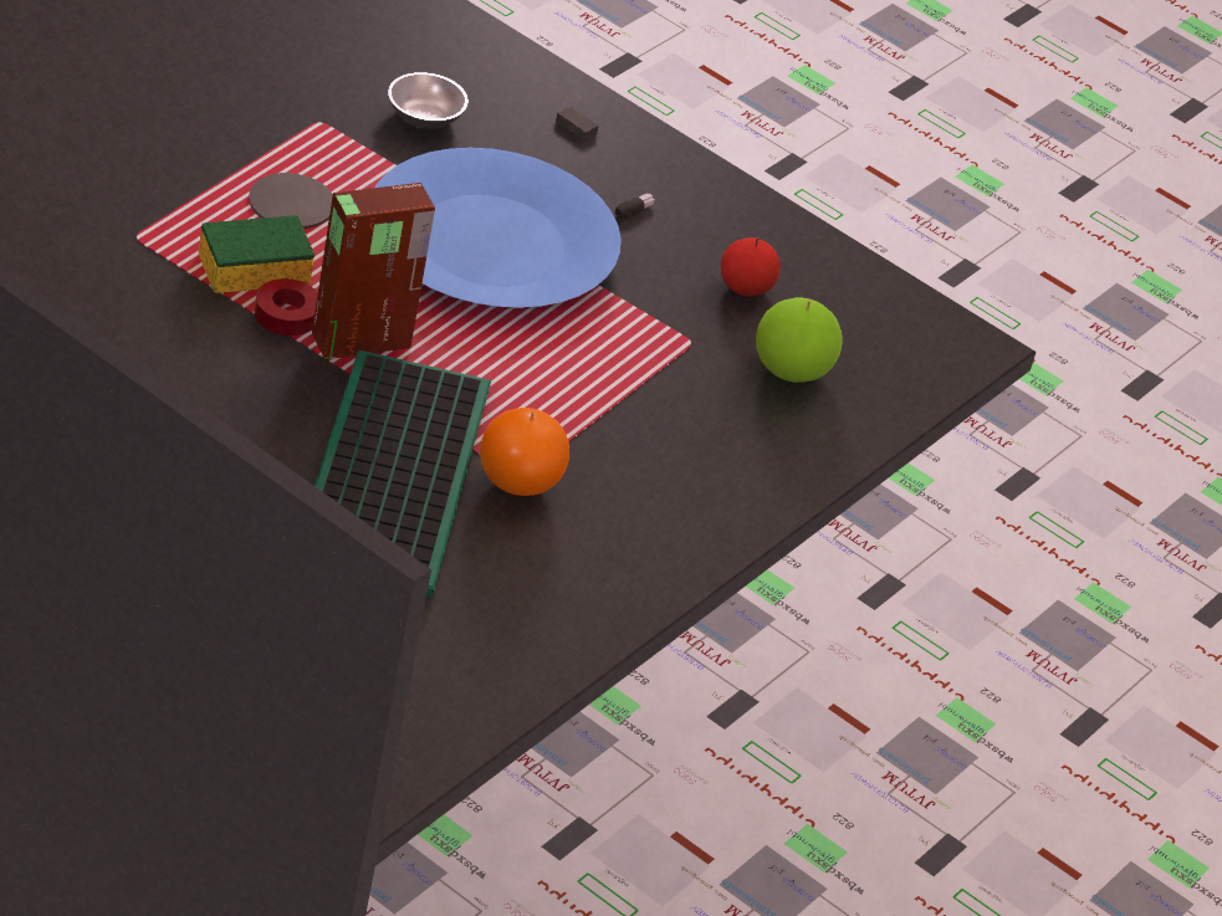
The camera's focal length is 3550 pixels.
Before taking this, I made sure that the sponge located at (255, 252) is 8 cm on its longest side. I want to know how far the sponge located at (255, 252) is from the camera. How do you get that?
Real size ≈ 8.0 cm, as given
Opposite edges: (200, 258), (311, 249)
Size in the image = √((311 - 200)² + (258 - 249)²) = 111 px
Depth = focal length × real size / size in the image = 3550 × 8.0 / 111 = 255.9 cm
